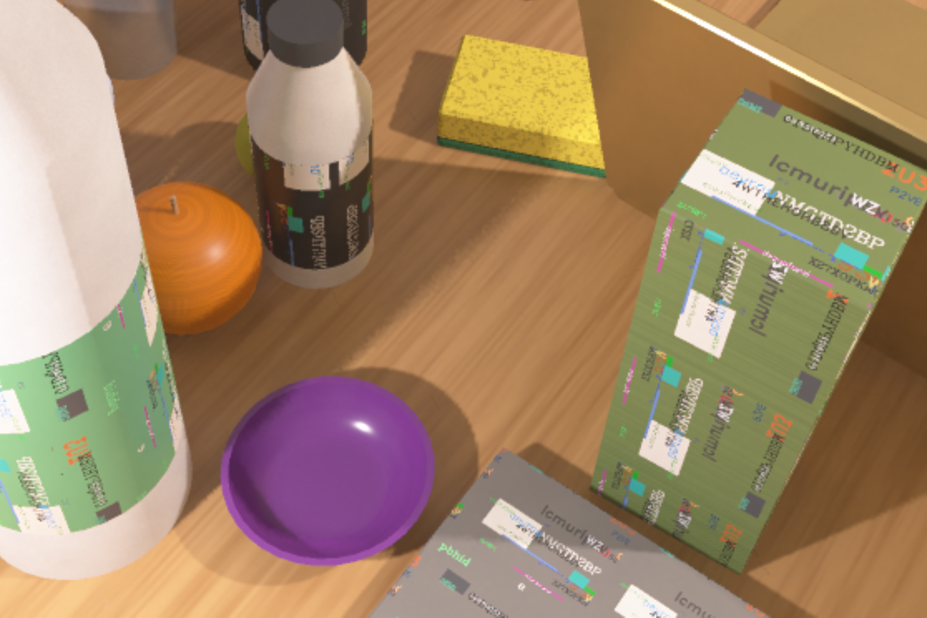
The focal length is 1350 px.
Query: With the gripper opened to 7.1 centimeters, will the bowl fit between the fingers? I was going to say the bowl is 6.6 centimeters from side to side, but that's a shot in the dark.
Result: No.
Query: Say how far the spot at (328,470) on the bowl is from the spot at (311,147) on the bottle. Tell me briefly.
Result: Close to 13.7 centimeters.
